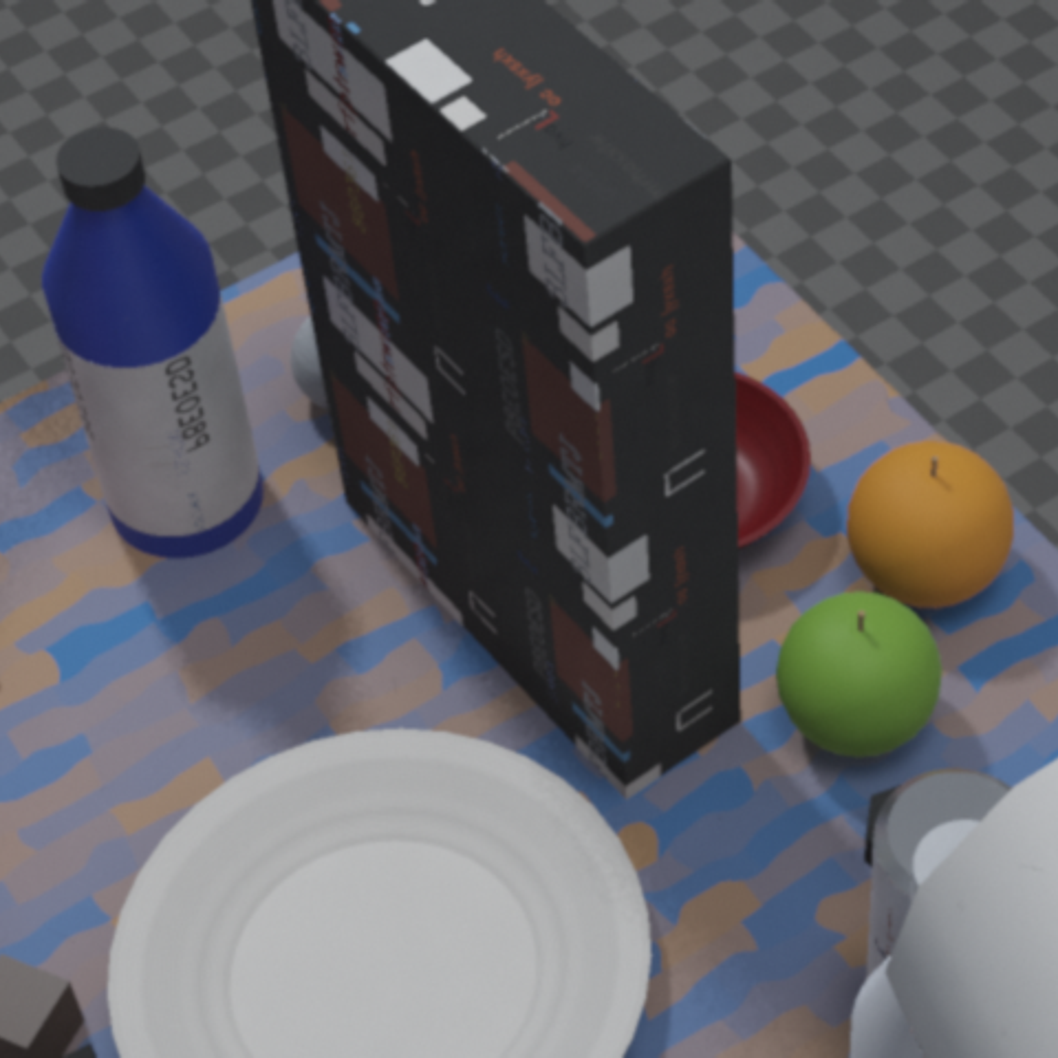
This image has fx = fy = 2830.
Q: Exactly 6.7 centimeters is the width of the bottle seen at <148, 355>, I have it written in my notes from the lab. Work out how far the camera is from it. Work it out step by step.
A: Physical span ≈ 6.7 cm (given)
Edges: (65, 365), (225, 318)
Span in pixels = √((225 - 65)² + (365 - 318)²) = 167 px
Distance = focal length · physical span / span in pixels = 2830 · 6.7 / 167 = 113.5 cm
